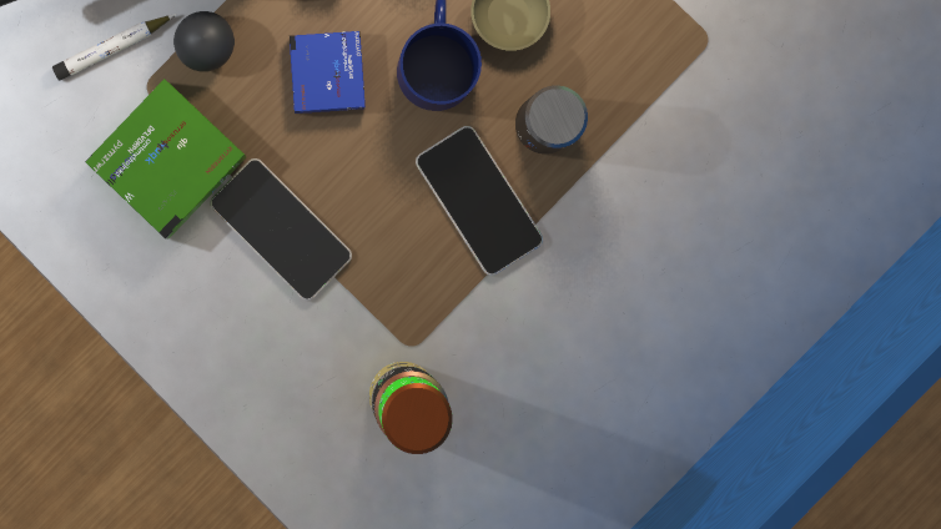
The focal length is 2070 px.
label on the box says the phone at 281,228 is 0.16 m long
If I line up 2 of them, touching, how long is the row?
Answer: 0.32 m
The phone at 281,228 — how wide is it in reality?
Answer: 0.08 m
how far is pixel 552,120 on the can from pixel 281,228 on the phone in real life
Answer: 0.34 m
